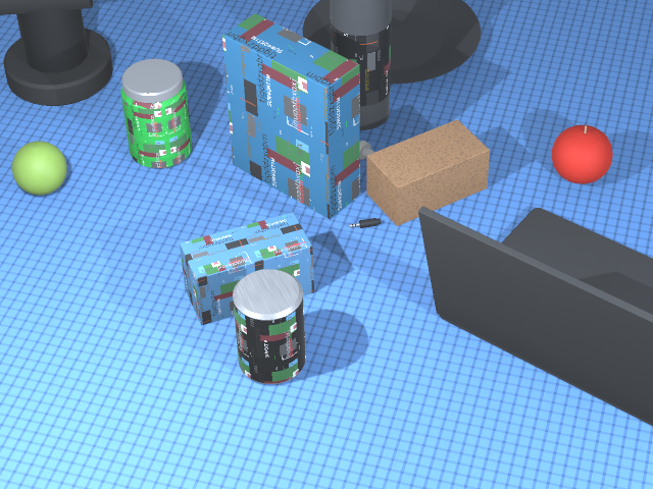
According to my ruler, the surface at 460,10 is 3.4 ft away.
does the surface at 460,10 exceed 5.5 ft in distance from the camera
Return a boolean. False
